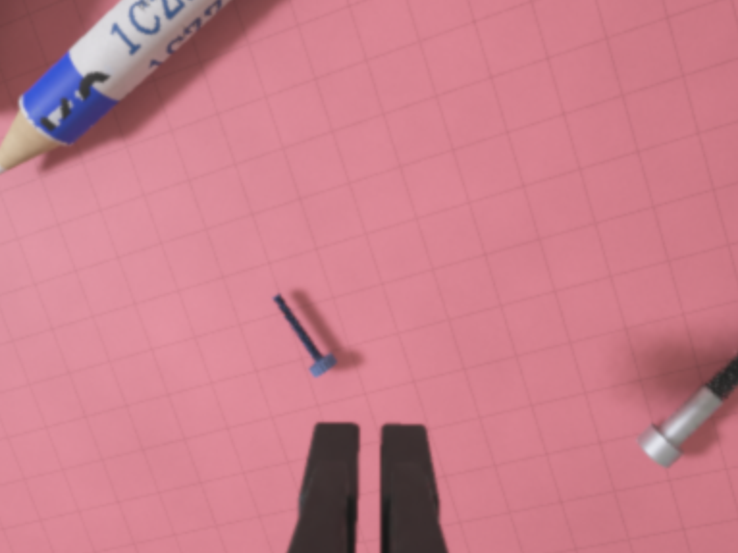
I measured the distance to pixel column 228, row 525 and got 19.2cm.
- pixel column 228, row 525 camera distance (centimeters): 19.2
